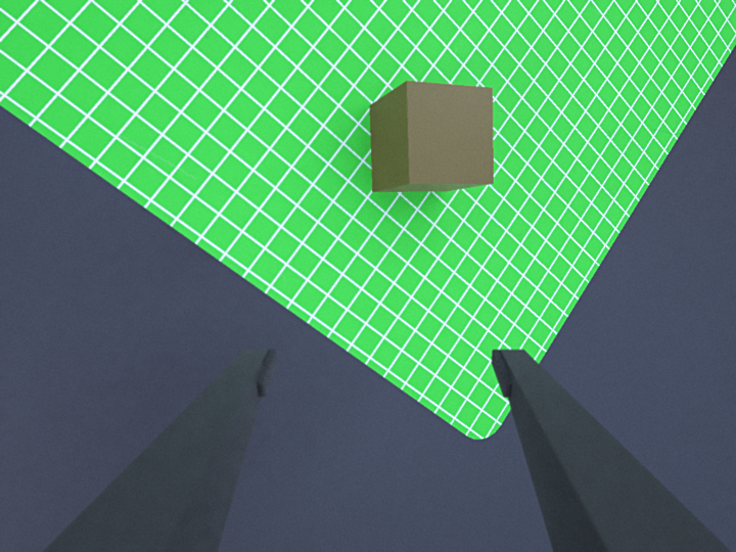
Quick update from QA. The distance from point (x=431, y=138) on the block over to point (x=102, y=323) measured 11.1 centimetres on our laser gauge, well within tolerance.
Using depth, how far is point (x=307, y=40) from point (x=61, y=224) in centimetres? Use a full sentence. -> The segment joining point (x=307, y=40) and point (x=61, y=224) has a length of 9.3 centimetres.
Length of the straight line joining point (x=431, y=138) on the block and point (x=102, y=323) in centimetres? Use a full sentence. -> Point (x=431, y=138) on the block and point (x=102, y=323) are 11.1 centimetres apart.
